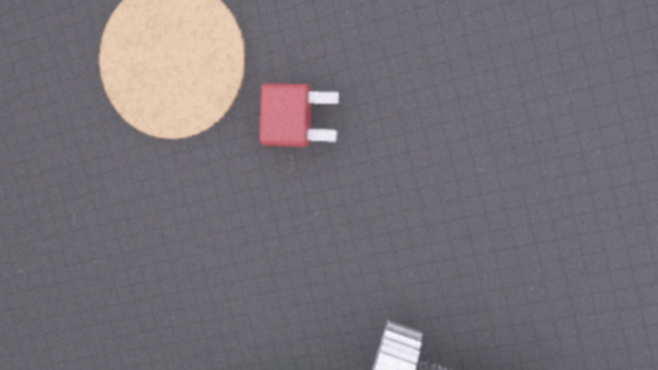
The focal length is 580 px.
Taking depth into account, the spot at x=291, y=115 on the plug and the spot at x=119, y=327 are 19.5 centimetres apart.
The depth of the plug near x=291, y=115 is 33.9 centimetres.
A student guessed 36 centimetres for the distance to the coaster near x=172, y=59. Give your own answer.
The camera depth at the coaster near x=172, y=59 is 36.1 centimetres.
